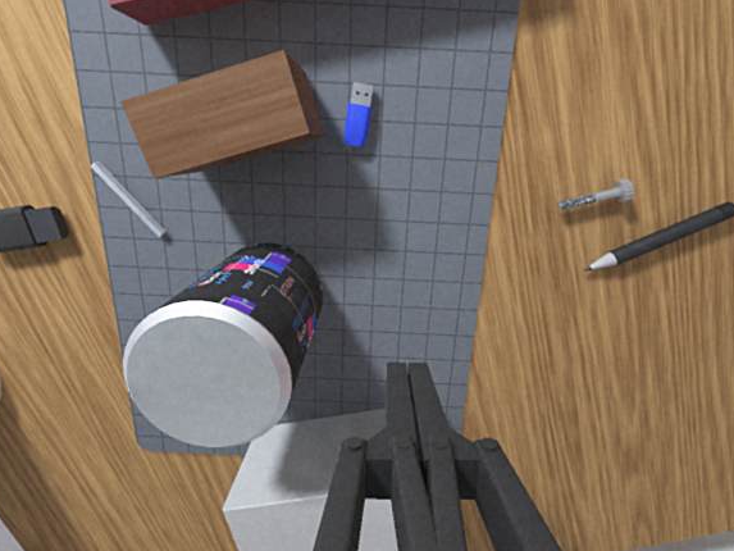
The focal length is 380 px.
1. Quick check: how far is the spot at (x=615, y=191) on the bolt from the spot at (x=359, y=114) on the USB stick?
The distance from the spot at (x=615, y=191) on the bolt to the spot at (x=359, y=114) on the USB stick is 166 mm.
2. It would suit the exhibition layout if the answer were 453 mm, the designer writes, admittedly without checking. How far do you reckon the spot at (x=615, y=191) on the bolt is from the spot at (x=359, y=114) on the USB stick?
A string stretched from the spot at (x=615, y=191) on the bolt to the spot at (x=359, y=114) on the USB stick would measure 166 mm.
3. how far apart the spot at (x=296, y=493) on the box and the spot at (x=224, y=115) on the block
The segment joining the spot at (x=296, y=493) on the box and the spot at (x=224, y=115) on the block has a length of 221 mm.
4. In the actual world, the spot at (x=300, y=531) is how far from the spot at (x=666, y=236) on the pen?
The distance from the spot at (x=666, y=236) on the pen to the spot at (x=300, y=531) is 299 mm.
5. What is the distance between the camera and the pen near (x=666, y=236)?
The distance from the camera to the pen near (x=666, y=236) is 242 mm.
